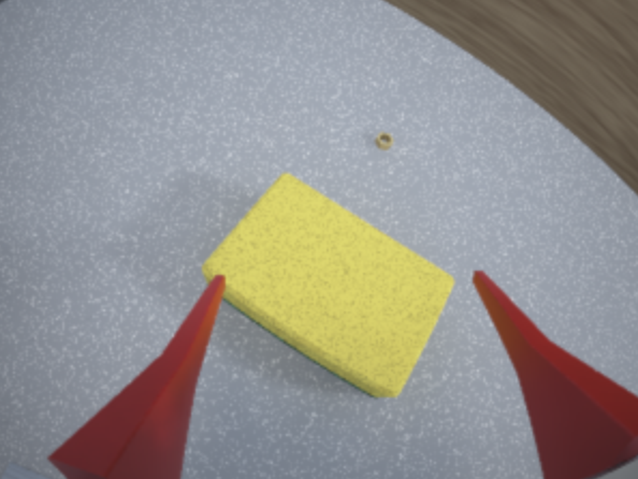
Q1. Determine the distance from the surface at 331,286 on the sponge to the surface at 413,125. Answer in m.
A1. They're about 0.135 metres apart.

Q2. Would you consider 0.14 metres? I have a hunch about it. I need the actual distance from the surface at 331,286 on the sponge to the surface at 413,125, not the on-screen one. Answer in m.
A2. Approximately 0.135 metres.

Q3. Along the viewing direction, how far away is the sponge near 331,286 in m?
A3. 0.149 metres from the camera.

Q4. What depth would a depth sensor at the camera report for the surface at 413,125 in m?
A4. Roughly 0.23 metres.

